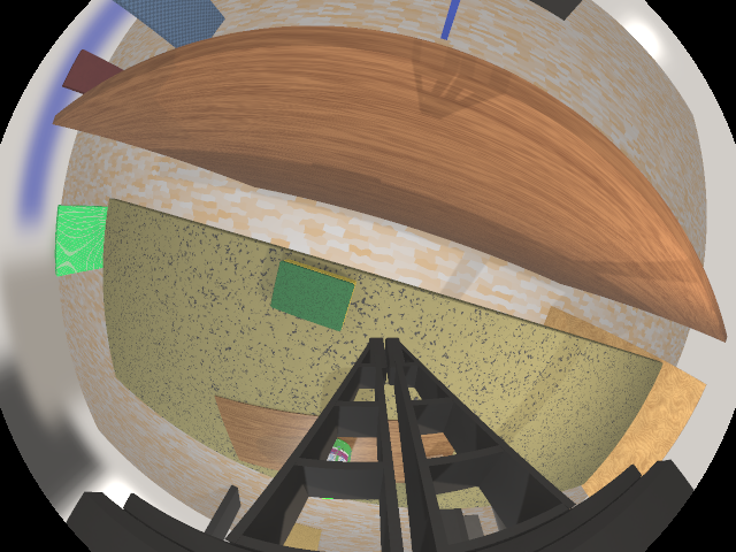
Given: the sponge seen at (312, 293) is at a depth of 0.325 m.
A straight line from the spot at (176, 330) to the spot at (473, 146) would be 0.574 m long.
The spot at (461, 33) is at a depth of 0.92 m.
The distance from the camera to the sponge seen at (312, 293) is 0.325 m.
